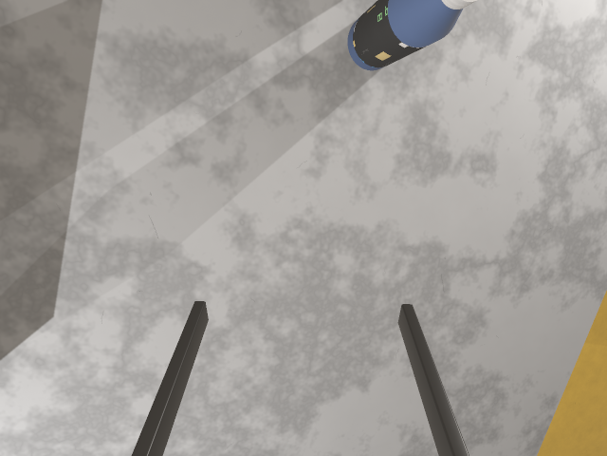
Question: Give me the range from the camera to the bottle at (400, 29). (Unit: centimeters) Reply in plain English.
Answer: Measured from the camera, the bottle at (400, 29) is 26.6 cm away.

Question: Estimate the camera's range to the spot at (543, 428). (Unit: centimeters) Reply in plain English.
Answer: Relative to the camera, the spot at (543, 428) sits at a depth of 55.3 cm.

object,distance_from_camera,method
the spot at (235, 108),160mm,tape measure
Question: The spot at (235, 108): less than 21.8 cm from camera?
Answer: Yes

